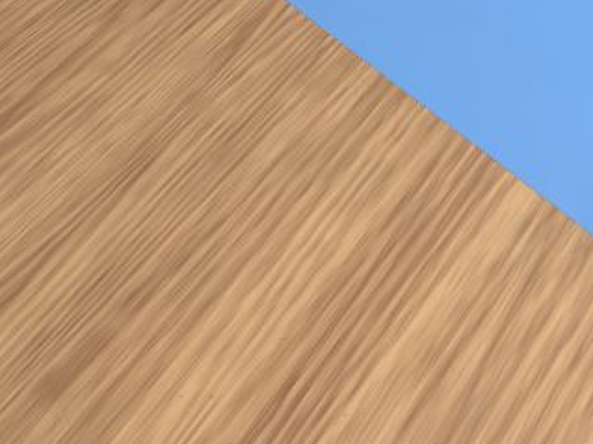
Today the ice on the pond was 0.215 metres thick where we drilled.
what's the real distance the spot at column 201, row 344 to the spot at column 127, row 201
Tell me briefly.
About 0.118 metres.
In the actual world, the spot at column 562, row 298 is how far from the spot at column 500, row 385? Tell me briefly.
Close to 0.057 metres.
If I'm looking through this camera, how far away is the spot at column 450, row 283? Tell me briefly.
Somewhere near 0.413 metres.
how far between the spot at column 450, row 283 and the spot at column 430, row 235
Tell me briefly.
Estimated: 0.033 metres.
